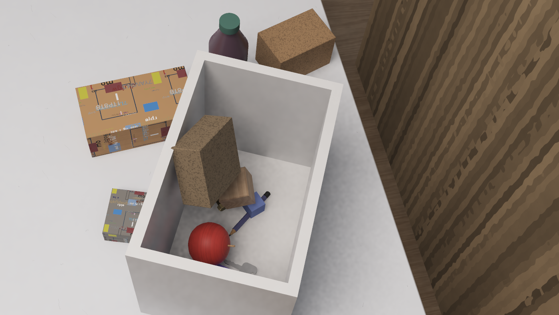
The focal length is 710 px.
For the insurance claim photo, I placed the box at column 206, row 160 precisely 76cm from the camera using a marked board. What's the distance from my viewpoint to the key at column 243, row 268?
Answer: 89.5cm
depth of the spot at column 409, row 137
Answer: 167cm
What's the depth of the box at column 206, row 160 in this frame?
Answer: 76cm
